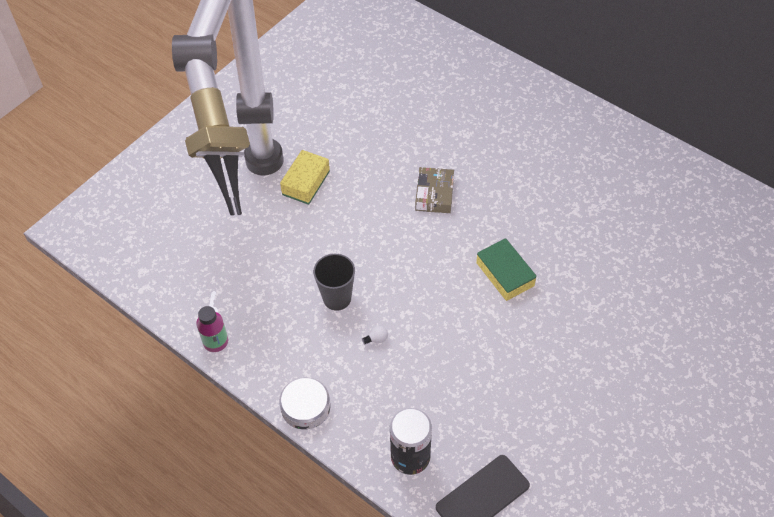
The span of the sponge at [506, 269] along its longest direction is 0.11 m.
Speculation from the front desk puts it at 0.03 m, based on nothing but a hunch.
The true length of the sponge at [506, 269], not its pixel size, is 0.11 m.
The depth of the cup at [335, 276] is 1.81 m.
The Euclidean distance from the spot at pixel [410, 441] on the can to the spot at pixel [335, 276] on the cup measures 0.39 m.
